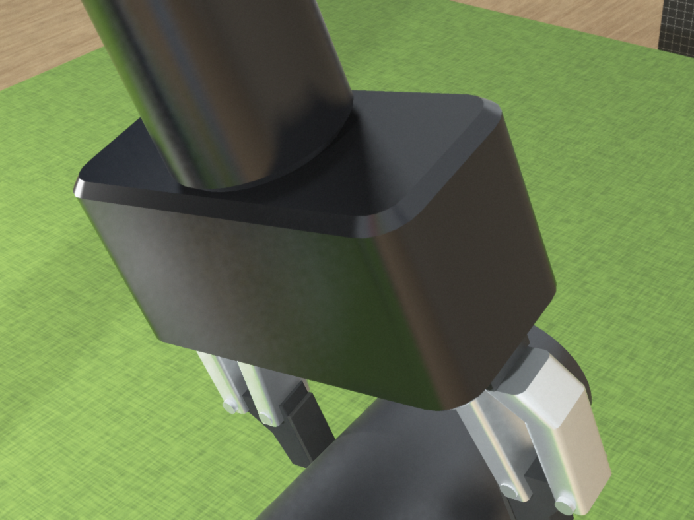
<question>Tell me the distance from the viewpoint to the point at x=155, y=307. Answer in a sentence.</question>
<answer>I'd say 29.4 cm.</answer>
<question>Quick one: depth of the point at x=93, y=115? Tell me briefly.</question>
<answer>Close to 135.3 cm.</answer>
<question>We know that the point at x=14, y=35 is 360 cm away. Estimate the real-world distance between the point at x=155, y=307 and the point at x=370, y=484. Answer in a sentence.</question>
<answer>I get 6.8 cm.</answer>
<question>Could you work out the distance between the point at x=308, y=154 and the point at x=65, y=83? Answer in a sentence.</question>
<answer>I get 122 cm.</answer>
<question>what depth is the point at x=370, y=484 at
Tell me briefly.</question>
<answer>28.9 cm.</answer>
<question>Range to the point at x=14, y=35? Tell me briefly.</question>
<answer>Depth: 360 cm.</answer>
